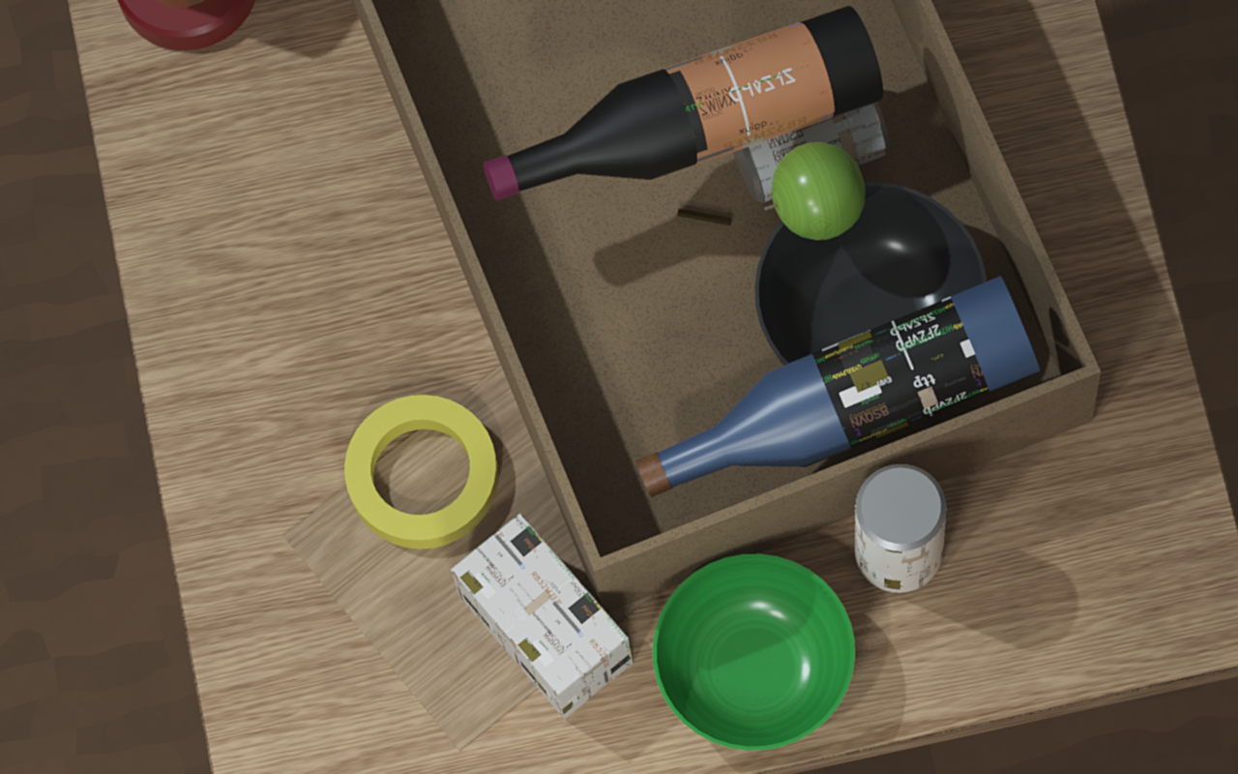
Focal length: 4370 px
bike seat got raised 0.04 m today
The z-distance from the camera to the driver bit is 3.38 m.
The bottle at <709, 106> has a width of 0.08 m.
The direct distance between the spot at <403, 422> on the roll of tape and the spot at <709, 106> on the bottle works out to 0.34 m.
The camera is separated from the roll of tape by 3.32 m.
